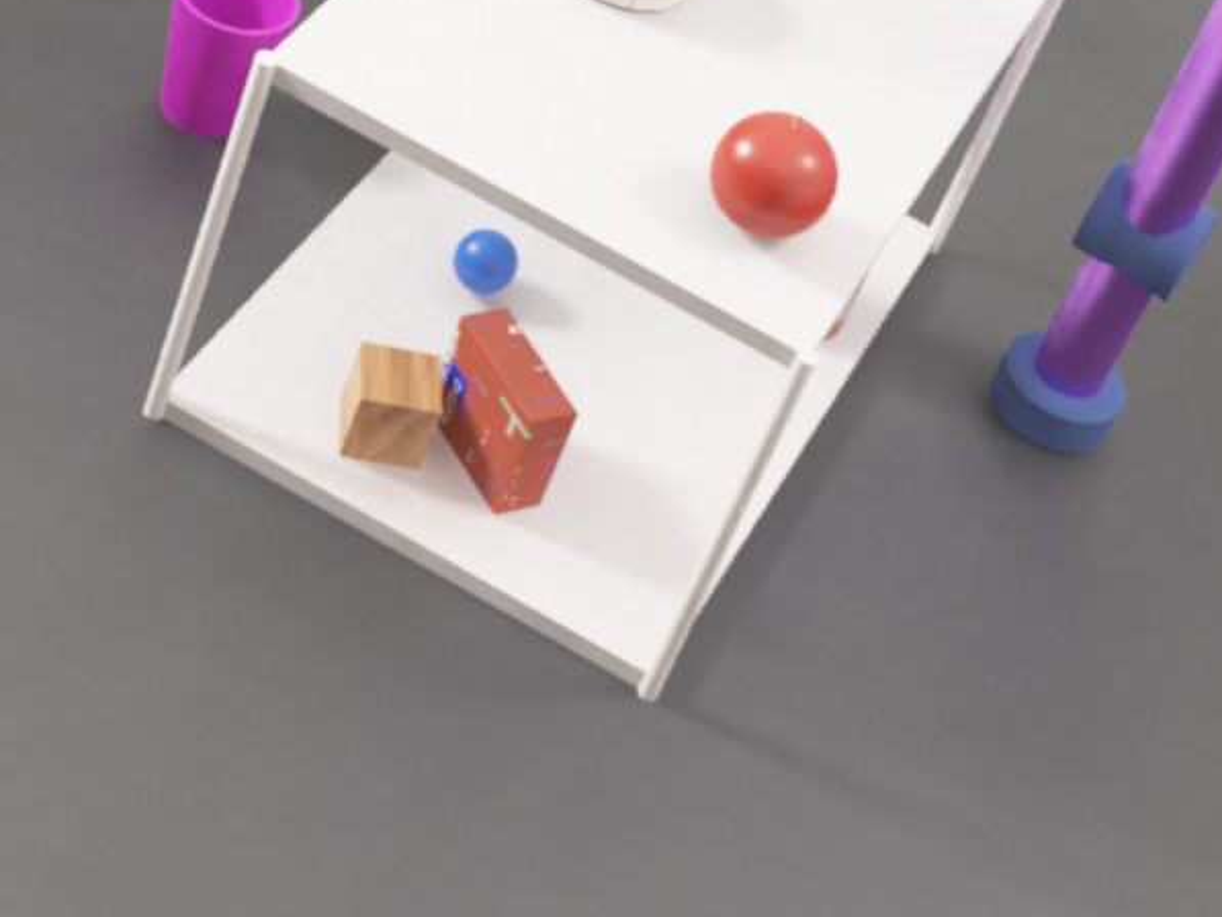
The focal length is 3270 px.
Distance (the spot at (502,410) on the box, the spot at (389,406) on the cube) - 6 centimeters
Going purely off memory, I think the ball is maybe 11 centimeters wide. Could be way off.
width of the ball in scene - 4 centimeters
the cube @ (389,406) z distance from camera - 180 centimeters
